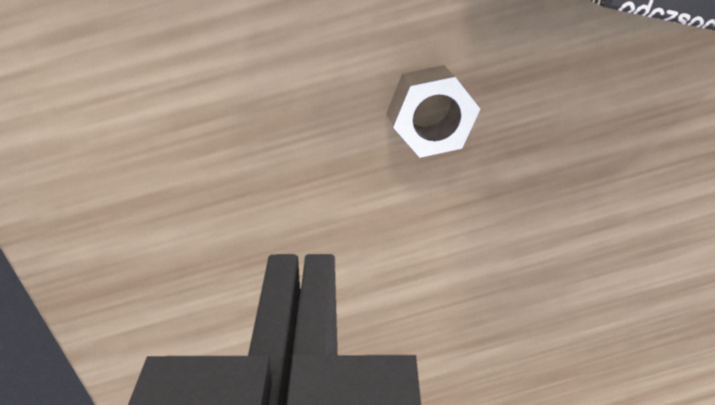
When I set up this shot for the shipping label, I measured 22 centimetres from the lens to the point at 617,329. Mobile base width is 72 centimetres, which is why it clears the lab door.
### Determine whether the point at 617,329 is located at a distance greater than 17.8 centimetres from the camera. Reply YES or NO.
YES

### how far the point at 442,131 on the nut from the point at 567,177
4.3 centimetres

